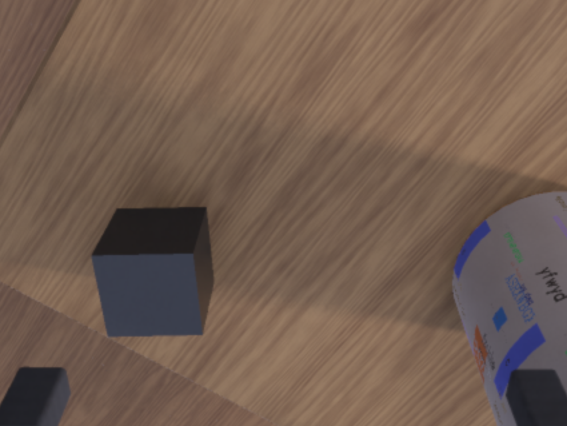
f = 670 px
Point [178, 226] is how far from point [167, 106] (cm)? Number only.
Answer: 4.3
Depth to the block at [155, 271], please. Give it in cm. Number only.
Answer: 23.1
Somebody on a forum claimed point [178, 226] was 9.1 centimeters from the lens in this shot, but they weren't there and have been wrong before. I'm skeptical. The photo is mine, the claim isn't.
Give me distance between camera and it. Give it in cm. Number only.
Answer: 24.4
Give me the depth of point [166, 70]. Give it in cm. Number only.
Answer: 23.3
